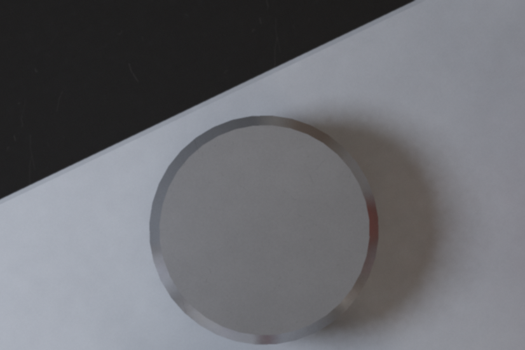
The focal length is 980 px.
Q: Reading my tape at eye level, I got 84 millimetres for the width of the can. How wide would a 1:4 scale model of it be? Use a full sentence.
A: That comes to 21 millimetres.
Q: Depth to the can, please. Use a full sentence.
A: Along the camera's viewing axis, the can is 358 millimetres out.
